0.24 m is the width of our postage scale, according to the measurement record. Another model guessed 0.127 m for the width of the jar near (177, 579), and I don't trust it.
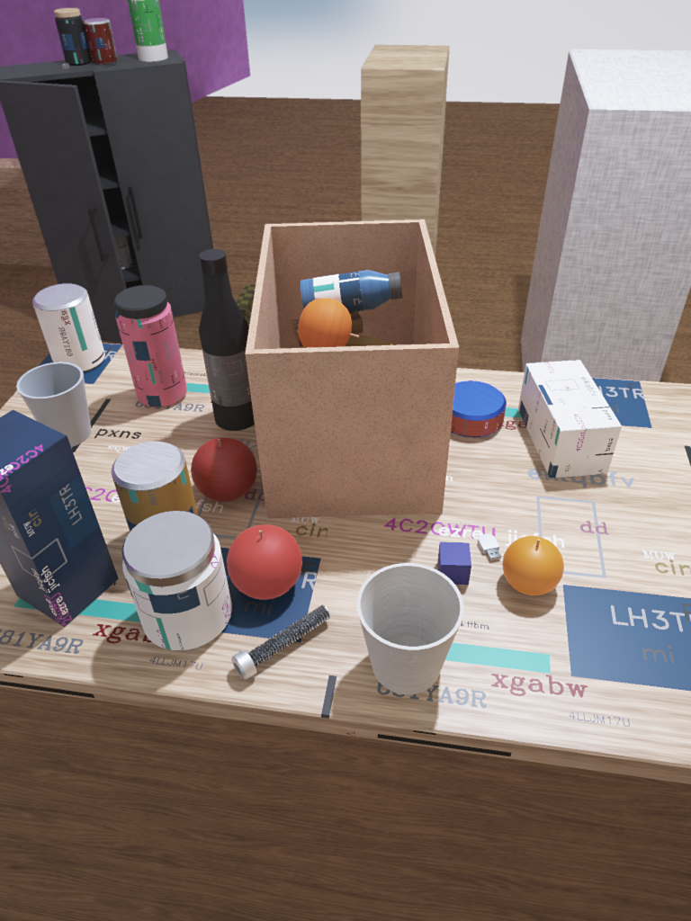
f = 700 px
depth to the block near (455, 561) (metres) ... 0.709
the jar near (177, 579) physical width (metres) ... 0.085
